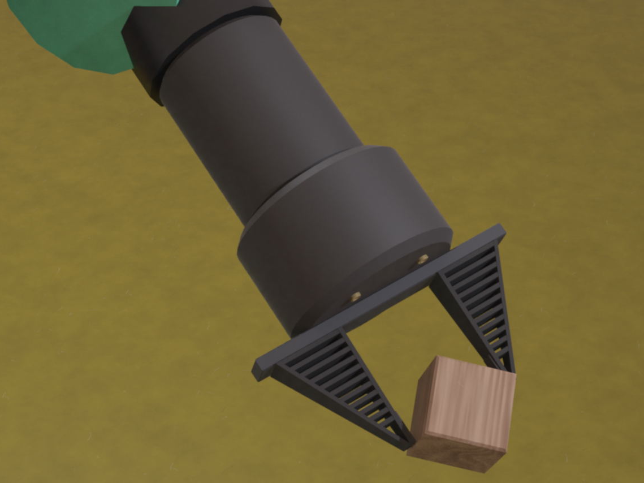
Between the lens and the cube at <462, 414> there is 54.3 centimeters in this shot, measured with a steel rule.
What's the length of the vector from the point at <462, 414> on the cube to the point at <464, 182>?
258.2 centimeters
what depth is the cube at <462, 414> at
54.3 centimeters
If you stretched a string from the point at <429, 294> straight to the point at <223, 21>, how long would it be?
218.2 centimeters
